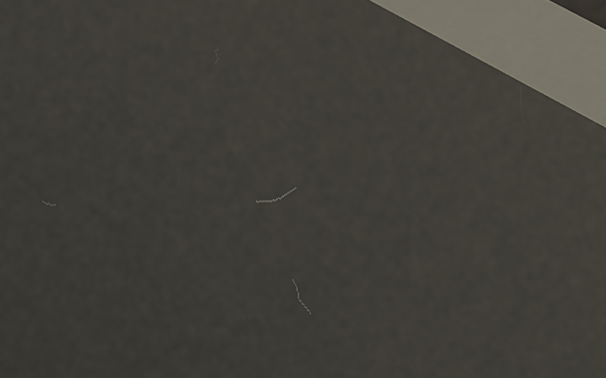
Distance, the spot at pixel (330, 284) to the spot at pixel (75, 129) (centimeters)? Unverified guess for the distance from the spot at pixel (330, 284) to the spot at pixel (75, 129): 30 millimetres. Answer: Close to 4.2 centimetres.
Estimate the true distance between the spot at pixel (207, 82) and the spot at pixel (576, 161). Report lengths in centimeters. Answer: About 5.6 centimetres, straight-line.
